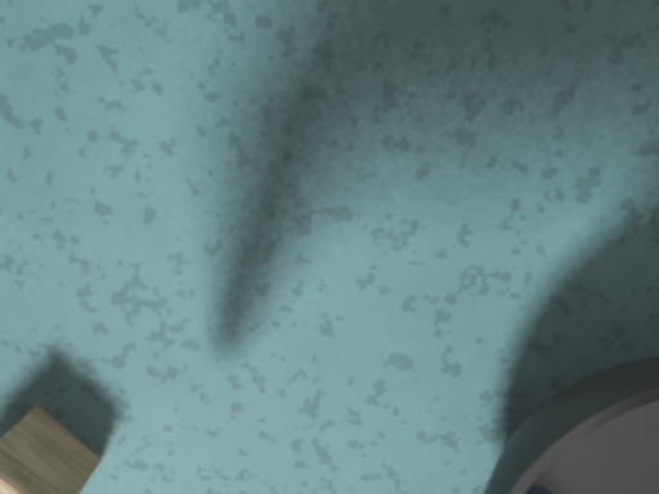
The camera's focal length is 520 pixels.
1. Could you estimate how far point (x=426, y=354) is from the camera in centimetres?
Approx. 15 cm
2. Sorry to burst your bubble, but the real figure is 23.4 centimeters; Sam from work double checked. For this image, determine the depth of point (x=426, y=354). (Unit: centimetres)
23.4 cm
